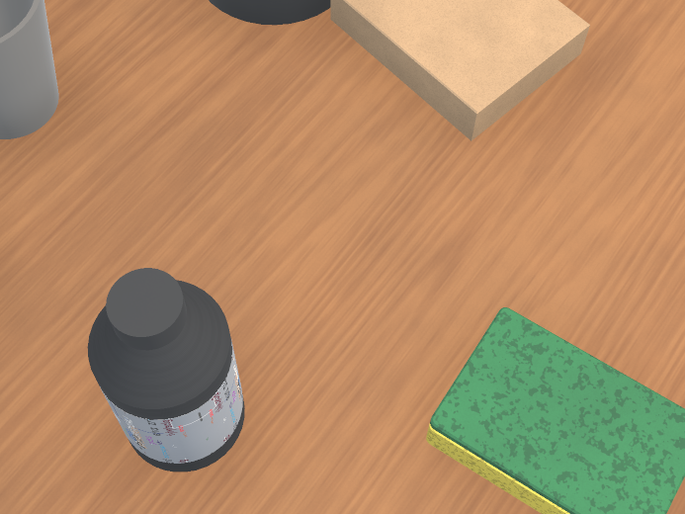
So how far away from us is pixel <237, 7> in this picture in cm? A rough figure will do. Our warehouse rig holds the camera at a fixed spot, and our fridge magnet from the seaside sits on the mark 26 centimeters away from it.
approximately 64 centimeters
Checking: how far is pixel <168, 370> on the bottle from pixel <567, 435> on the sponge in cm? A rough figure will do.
approximately 19 centimeters
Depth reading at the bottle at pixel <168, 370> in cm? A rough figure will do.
approximately 42 centimeters
